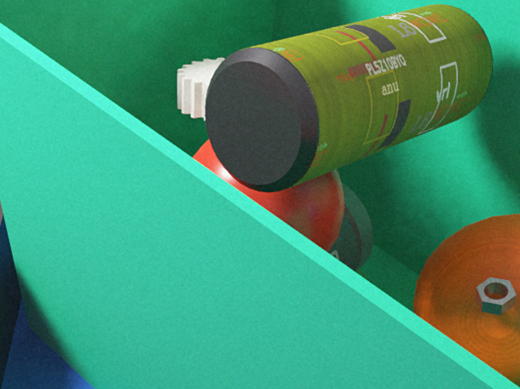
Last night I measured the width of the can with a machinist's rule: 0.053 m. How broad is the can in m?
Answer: 0.053 m
